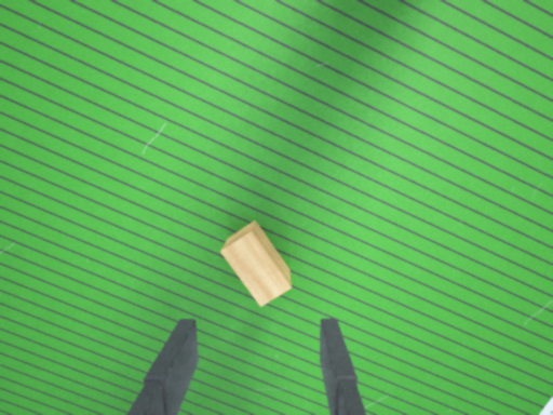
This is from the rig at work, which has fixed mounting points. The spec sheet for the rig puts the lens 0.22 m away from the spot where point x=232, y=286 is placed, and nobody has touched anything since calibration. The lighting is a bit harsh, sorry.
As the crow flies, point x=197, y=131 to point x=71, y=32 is 0.1 m.
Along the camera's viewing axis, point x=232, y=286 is 0.22 m out.
